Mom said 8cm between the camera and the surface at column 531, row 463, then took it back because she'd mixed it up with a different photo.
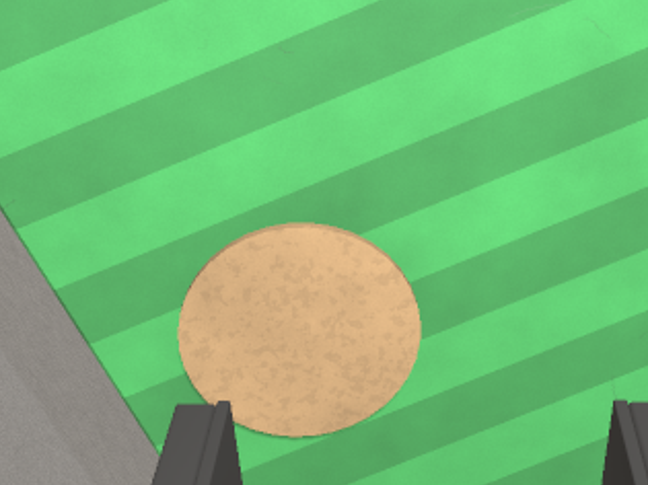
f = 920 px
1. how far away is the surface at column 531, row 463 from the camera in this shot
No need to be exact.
37cm
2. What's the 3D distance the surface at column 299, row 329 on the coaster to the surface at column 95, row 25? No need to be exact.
13cm
